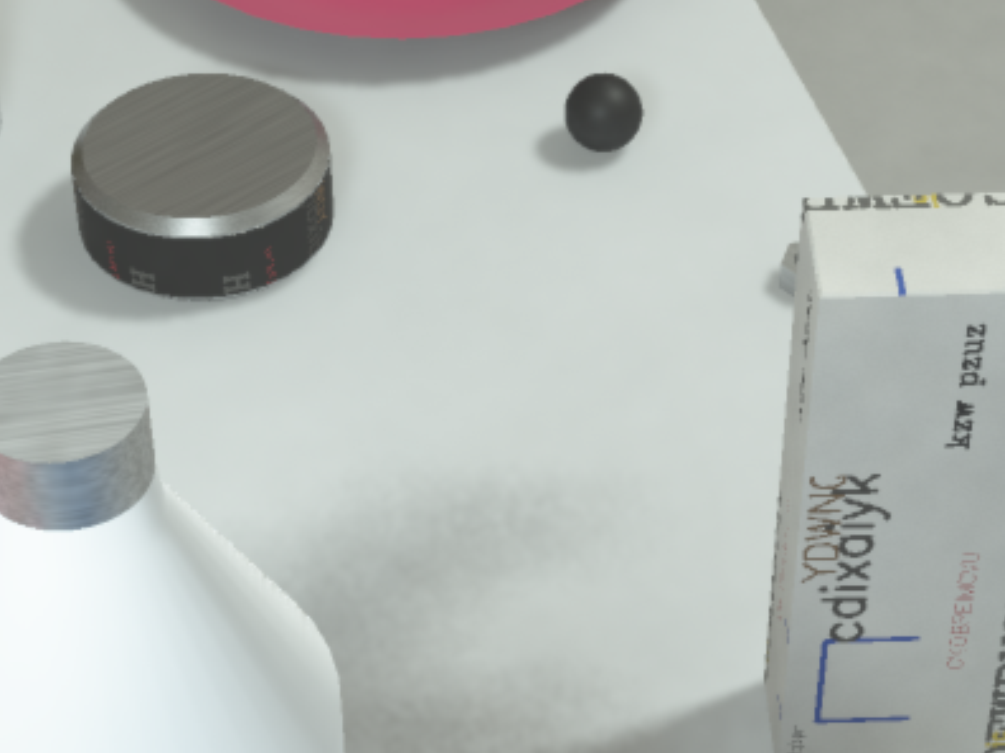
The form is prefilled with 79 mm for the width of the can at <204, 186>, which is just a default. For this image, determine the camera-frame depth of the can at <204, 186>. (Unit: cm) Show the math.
Physical size ≈ 8.3 cm
Edges: (75, 194), (331, 179)
Apparent size = √((331 − 75)² + (194 − 179)²) = 256 px
Focal length ≈ 3060 px
Depth = focal length × physical size ÷ apparent size = 3060 × 8.3 ÷ 256 = 99.2 cm
